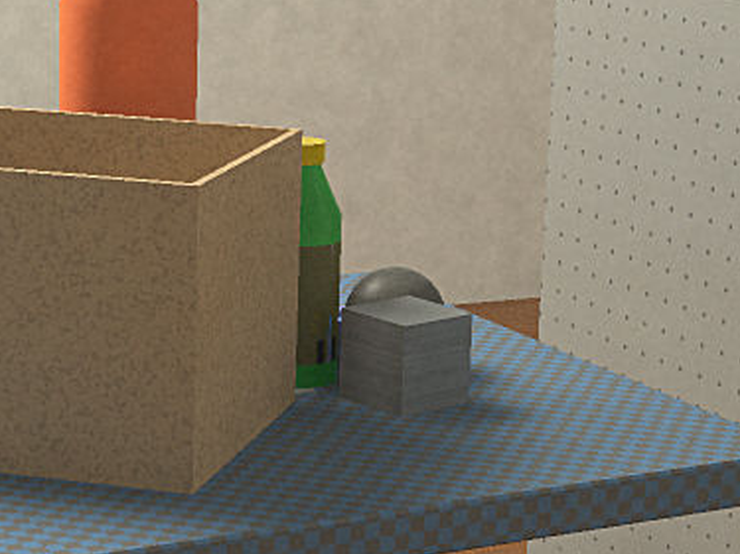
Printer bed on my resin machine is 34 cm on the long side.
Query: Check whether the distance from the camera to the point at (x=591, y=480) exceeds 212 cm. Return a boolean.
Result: False
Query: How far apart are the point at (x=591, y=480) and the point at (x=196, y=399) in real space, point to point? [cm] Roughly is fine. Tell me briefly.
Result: ~23 cm
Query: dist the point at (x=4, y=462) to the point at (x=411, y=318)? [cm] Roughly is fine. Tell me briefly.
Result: Around 28 cm.
